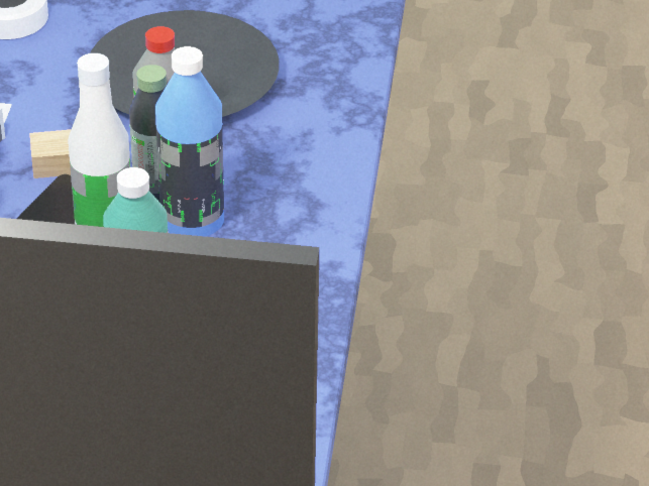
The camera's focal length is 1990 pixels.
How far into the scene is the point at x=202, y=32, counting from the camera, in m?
~2.32 meters.
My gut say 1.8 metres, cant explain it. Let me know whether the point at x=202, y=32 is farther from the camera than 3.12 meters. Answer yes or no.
No.
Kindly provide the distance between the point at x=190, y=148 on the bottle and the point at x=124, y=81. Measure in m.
~0.31 meters.
